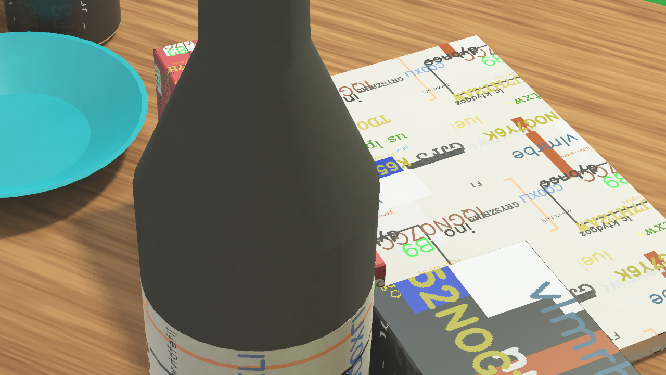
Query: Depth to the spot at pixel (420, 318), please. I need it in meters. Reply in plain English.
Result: The camera is 0.473 meters from the spot at pixel (420, 318).
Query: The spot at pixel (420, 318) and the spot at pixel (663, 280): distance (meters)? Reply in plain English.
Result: About 0.214 meters apart.
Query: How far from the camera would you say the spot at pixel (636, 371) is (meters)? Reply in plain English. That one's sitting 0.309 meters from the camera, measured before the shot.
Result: The stated value is 0.309 meters.
